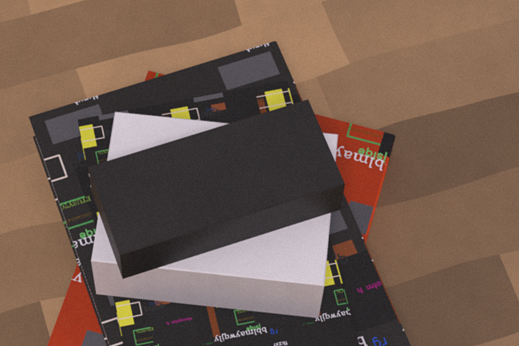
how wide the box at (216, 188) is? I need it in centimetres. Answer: 6.4 cm.
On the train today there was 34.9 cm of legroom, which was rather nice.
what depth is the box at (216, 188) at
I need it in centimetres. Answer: 85.5 cm.
